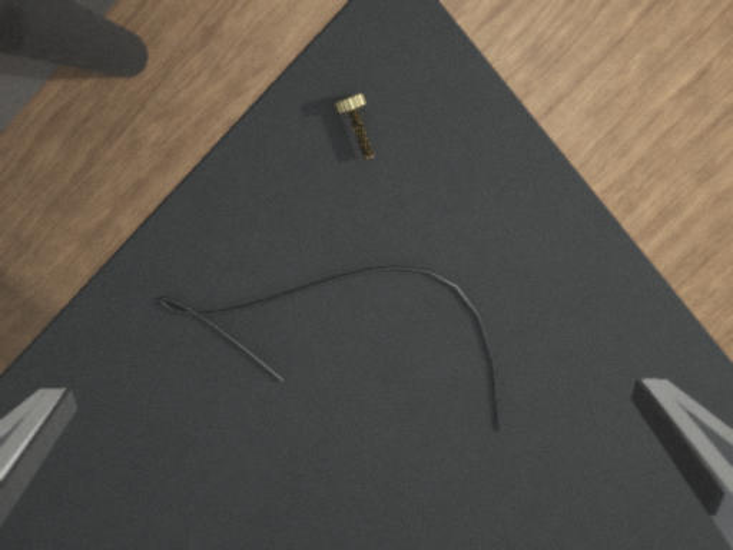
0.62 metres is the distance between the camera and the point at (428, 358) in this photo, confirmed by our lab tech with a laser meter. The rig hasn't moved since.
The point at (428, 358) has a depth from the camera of 0.62 metres.
